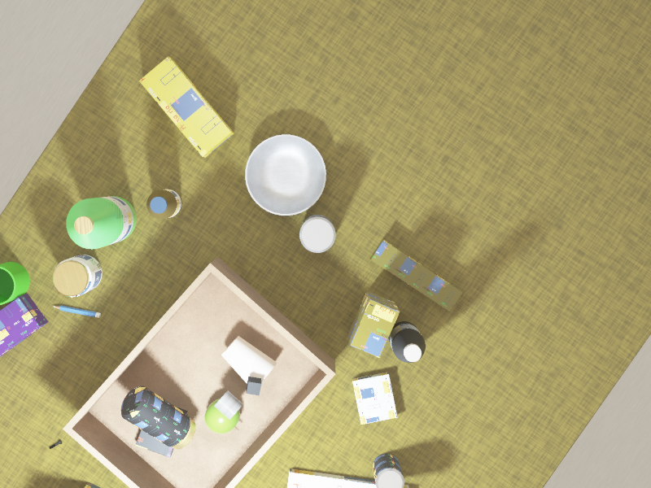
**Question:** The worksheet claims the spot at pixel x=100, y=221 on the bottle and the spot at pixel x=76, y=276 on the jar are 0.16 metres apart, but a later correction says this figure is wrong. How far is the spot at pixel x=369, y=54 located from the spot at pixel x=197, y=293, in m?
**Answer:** The spot at pixel x=369, y=54 and the spot at pixel x=197, y=293 are 0.56 metres apart.

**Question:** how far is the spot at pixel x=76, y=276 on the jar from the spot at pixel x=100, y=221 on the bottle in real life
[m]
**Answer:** The direct distance between the spot at pixel x=100, y=221 on the bottle and the spot at pixel x=76, y=276 on the jar works out to 0.18 metres.

